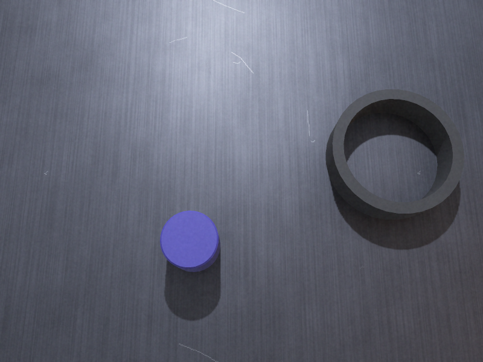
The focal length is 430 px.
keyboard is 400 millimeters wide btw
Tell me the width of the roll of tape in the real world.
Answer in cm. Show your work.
Depth: about 30.9 cm
Edges: (332, 184), (453, 123)
Apparent size = sqrt((453 - 332)^2 + (184 - 123)^2) = 136 px
True size = depth * apparent size / focal length = 30.9 * 136 / 430 = 9.8 cm
